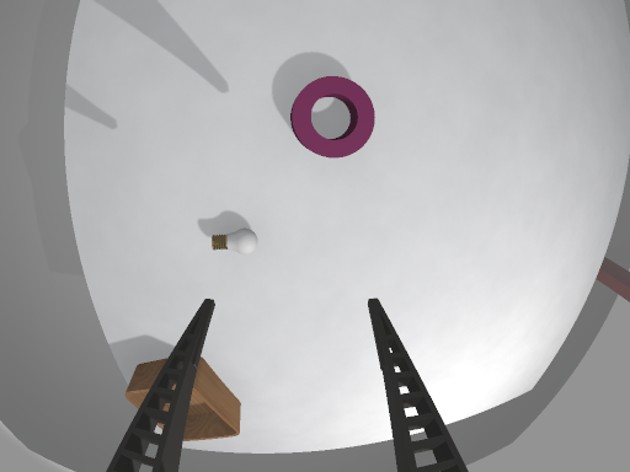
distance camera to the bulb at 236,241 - 195 mm
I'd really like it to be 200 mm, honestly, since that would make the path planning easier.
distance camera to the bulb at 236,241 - 195 mm
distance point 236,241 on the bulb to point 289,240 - 44 mm
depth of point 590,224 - 284 mm
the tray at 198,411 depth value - 286 mm
